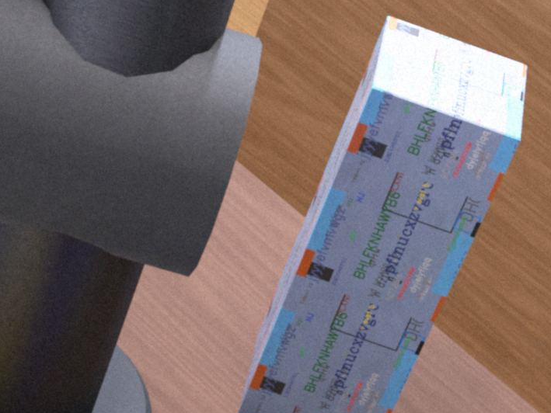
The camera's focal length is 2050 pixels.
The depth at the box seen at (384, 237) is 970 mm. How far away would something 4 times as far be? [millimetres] Going by the figure you gave, it's 3880 mm.
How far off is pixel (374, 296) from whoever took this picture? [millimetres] It's 990 mm away.
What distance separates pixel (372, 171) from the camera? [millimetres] The depth is 950 mm.
